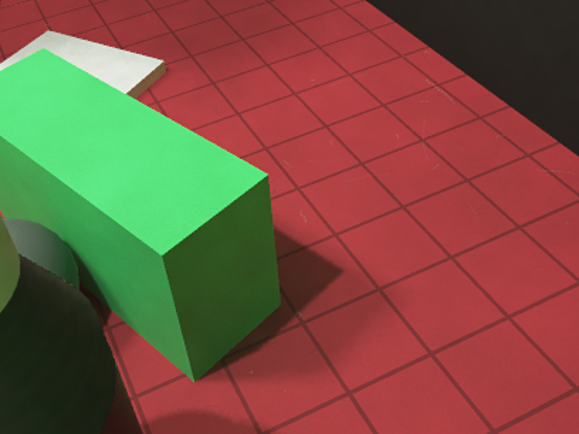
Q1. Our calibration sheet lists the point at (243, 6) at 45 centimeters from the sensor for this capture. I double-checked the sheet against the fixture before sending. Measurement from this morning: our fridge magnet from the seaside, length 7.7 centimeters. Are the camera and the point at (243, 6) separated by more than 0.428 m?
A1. Yes.

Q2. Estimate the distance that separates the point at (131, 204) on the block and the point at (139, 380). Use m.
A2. Around 0.071 m.

